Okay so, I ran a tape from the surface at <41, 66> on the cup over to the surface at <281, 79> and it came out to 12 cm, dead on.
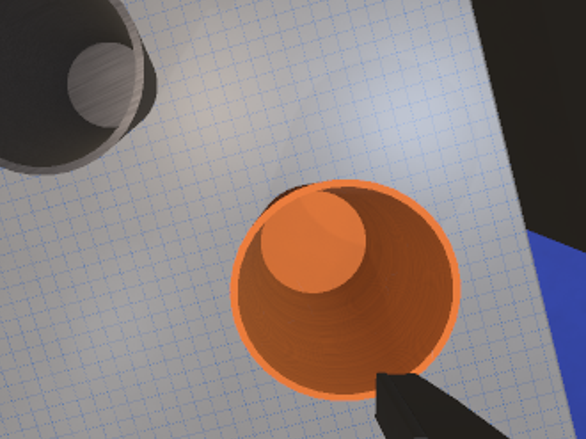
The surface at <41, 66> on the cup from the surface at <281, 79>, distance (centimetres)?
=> 12 cm
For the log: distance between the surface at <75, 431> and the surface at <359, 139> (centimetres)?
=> about 22.9 cm
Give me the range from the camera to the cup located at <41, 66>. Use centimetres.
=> about 21.4 cm
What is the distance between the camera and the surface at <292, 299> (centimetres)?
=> about 27.1 cm
